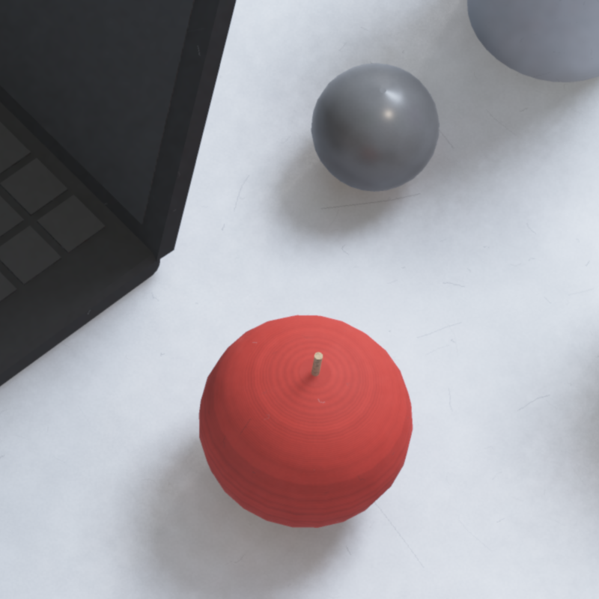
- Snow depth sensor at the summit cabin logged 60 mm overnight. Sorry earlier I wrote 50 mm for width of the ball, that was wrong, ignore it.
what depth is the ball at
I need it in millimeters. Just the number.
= 920
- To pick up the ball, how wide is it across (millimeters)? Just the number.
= 42
